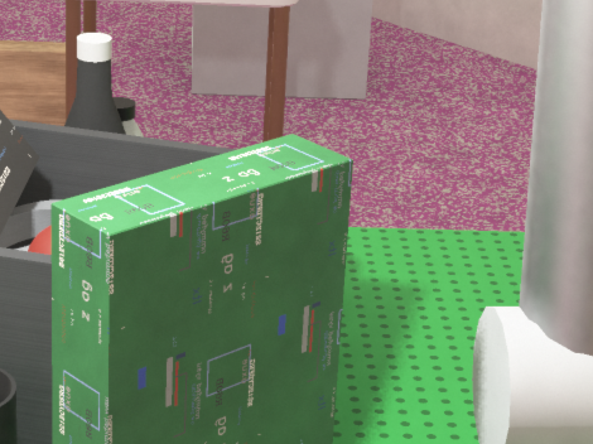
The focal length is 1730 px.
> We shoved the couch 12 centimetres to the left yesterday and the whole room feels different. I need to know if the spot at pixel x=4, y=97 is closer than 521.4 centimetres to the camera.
yes
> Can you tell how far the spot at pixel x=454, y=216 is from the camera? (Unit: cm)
339.5
